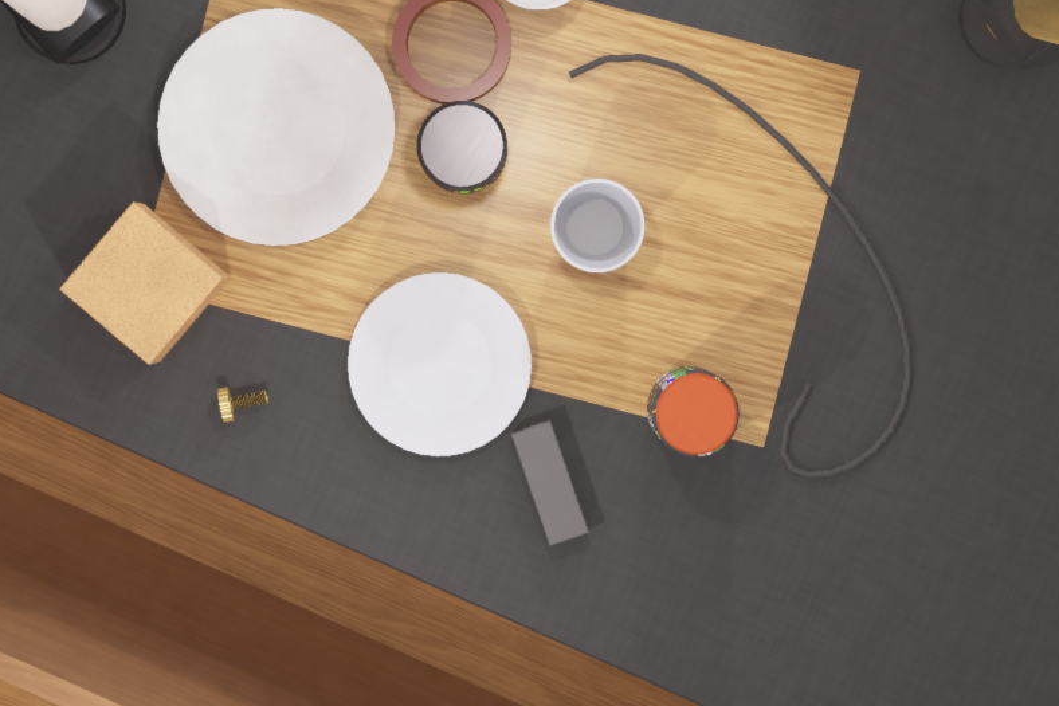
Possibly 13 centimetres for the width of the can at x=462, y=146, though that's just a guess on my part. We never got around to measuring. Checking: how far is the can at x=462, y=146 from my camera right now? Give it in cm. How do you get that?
True size ~ 7.3 cm
Edge pixels: (416, 147), (506, 147)
Size in pixels = 506 - 416 = 90 px
Focal length ~ 3330 px
Depth = focal length * true size / size in pixels = 3330 * 7.3 / 90 = 270.1 cm
